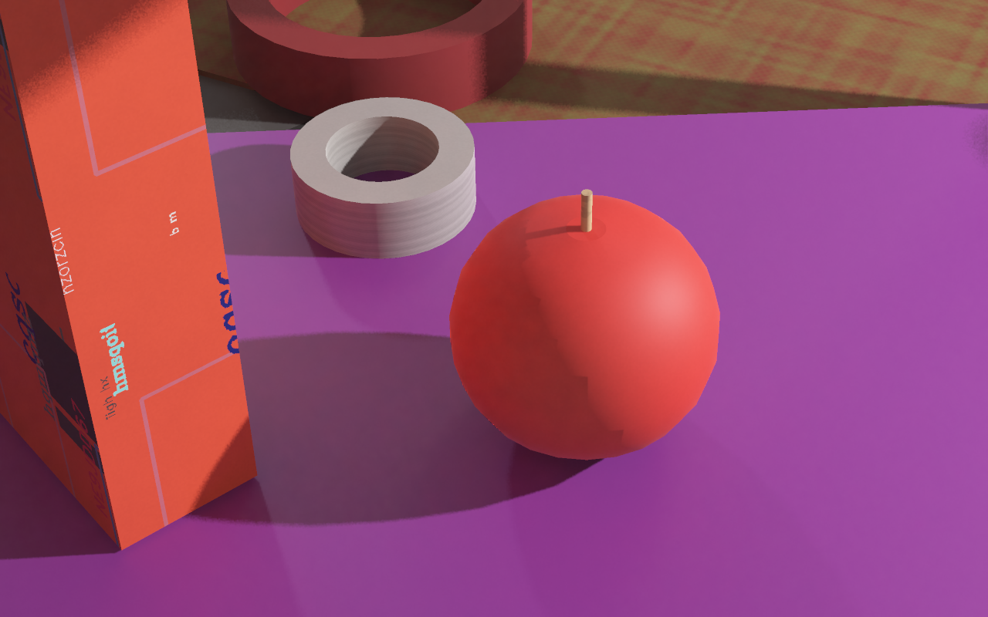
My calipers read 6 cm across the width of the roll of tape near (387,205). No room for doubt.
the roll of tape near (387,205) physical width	6 cm
